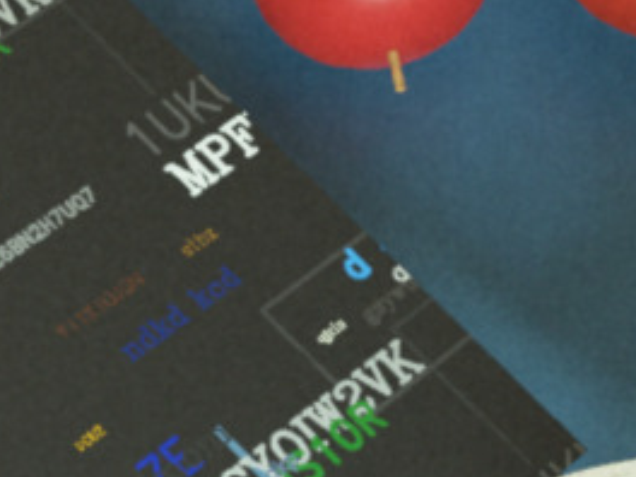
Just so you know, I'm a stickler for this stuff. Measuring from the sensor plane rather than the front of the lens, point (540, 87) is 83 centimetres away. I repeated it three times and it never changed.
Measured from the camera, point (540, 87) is 83 centimetres away.
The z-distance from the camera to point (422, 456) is 76 centimetres.
